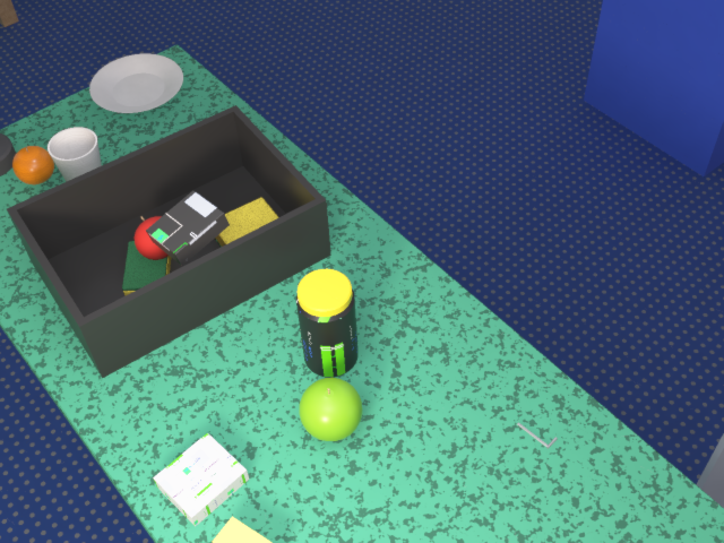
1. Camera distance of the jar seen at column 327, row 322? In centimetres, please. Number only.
116
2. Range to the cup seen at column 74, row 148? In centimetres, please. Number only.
149.5
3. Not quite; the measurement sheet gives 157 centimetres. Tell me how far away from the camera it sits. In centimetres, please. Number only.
157
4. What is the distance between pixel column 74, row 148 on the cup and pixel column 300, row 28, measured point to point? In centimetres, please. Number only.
178.7
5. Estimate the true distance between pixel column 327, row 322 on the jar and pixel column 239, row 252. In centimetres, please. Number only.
20.2
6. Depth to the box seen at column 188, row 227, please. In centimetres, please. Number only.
134.9
